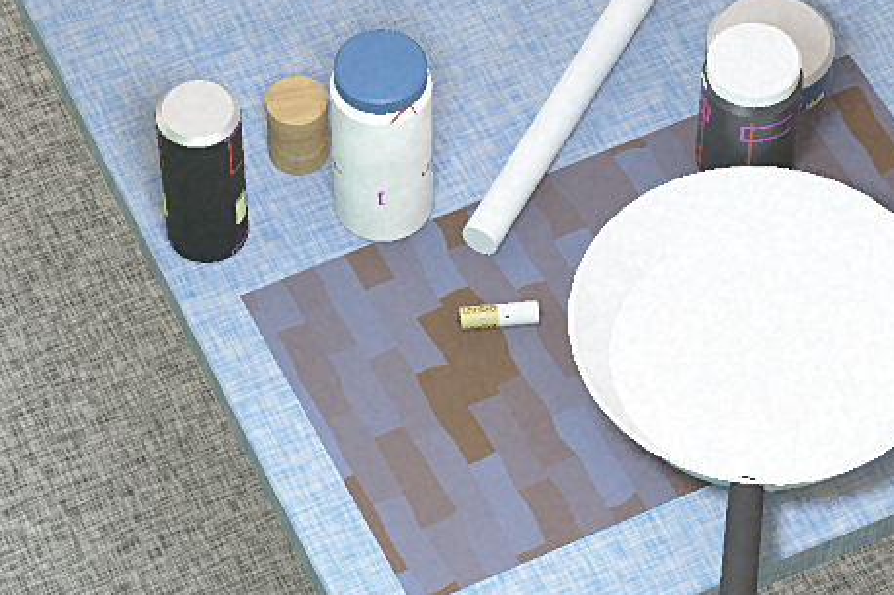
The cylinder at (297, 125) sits 8.5 ft from the camera.
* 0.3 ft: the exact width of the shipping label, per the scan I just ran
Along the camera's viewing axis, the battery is 8.4 ft out.
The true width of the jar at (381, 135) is 0.2 ft.
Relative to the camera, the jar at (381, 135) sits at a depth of 8.3 ft.
